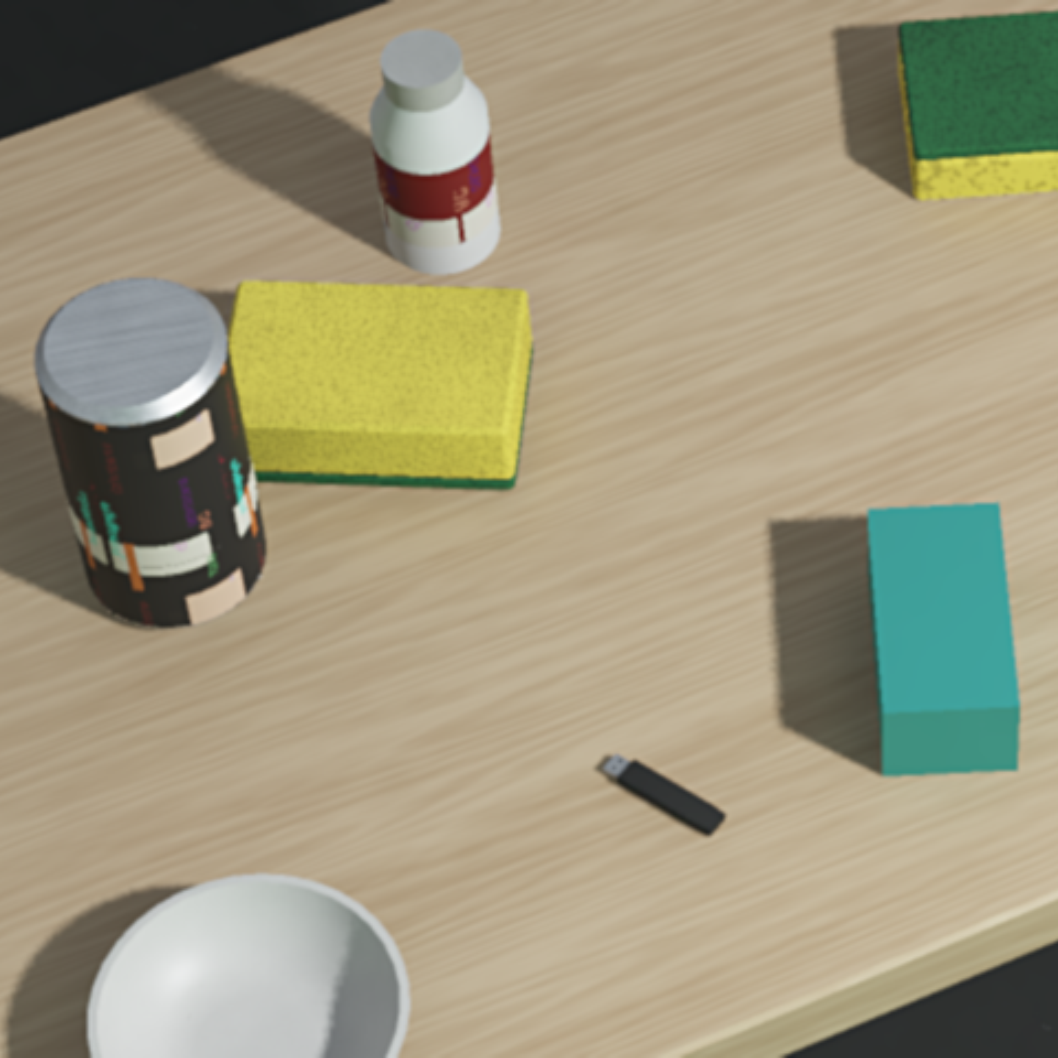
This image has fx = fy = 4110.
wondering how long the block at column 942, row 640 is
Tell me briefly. 0.1 metres end to end.
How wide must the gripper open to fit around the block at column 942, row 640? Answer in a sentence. It's about 0.05 metres across.
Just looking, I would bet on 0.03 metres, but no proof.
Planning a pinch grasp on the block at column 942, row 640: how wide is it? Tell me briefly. 0.05 metres
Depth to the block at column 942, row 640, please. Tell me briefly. 1.4 metres.
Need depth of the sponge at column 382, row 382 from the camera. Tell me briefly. Roughly 1.49 metres from the viewpoint.
